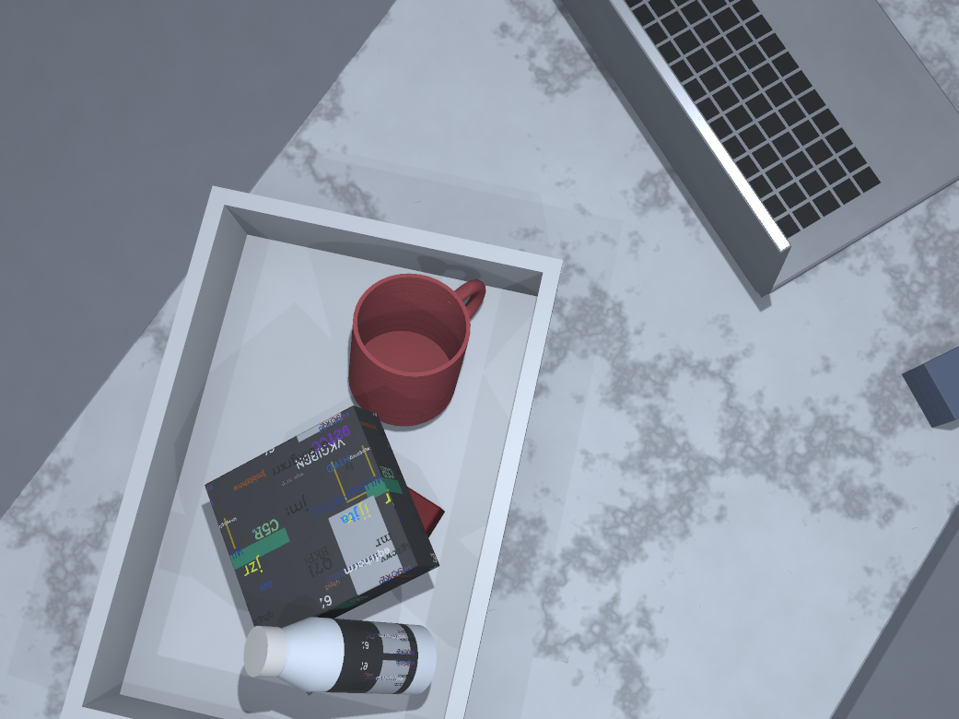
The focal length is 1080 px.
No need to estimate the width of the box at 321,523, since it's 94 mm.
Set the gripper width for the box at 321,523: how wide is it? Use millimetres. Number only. 94
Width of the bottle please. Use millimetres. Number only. 32
